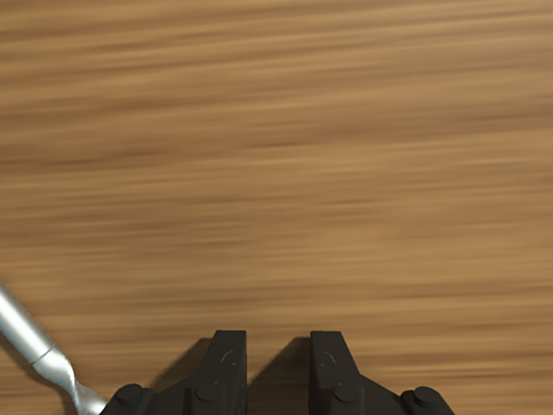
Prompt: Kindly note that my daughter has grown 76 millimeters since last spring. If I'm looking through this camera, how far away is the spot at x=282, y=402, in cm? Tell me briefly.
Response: The depth of the spot at x=282, y=402 is 12.1 cm.

